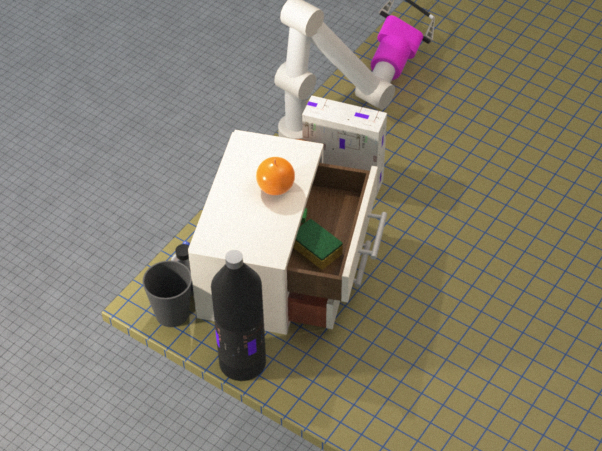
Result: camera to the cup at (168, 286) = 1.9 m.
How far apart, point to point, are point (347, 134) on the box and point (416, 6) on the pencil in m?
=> approximately 0.42 m
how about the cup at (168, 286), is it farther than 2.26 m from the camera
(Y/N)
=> N
